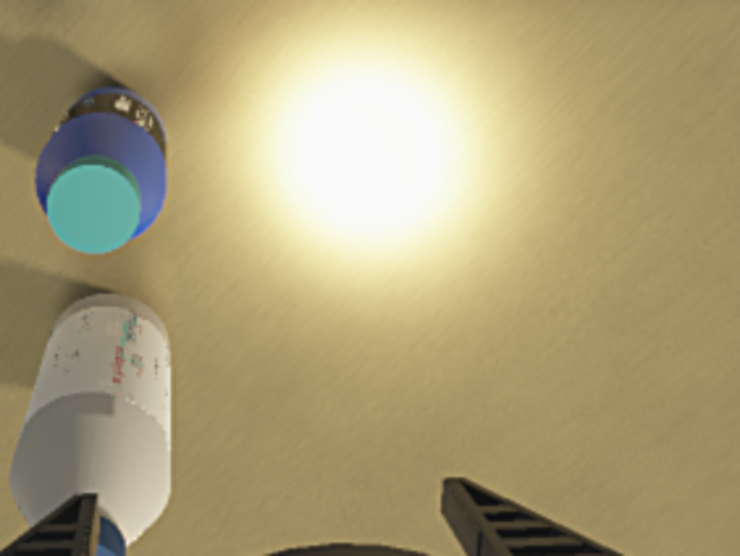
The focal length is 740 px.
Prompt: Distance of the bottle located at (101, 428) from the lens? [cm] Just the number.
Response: 24.7

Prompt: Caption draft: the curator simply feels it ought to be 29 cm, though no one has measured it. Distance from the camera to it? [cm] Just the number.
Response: 24.7

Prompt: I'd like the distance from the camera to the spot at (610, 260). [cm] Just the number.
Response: 40.4

